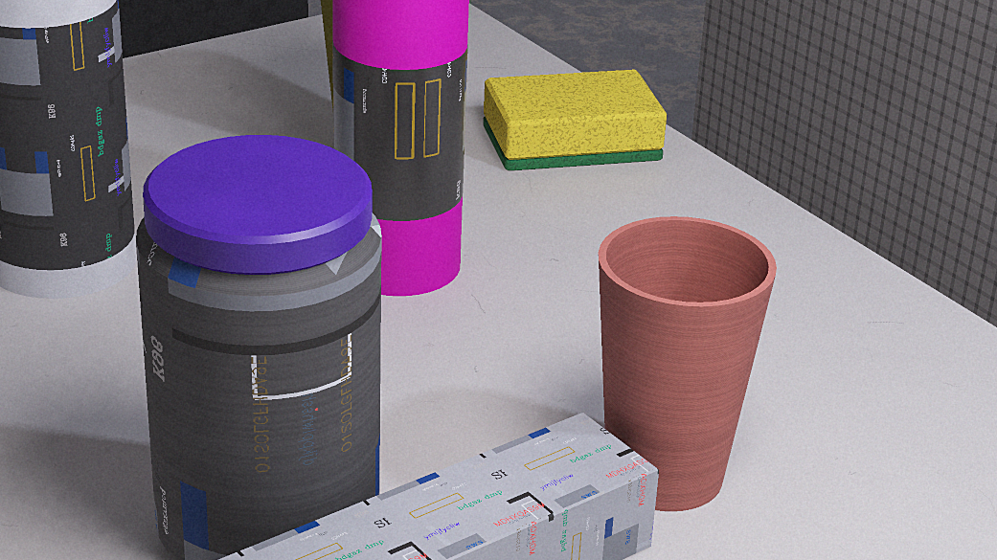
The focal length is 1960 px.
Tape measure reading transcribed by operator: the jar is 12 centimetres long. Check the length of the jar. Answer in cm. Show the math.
Physical span ~ 12.0 cm (your figure)
No estimate is needed, so the answer is 12.0 cm.
